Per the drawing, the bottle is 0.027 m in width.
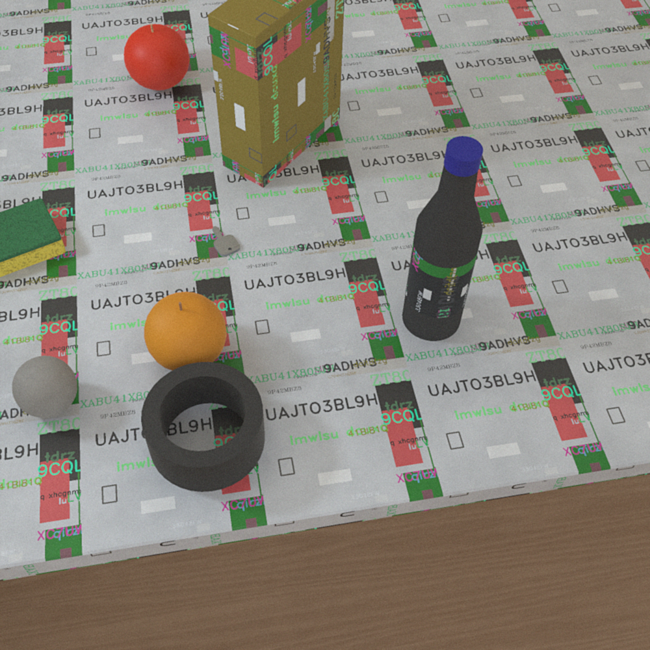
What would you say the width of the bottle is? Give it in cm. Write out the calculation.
Actual span = 2.7 cm (as stated)
There's nothing to calculate: the width is 2.7 cm.
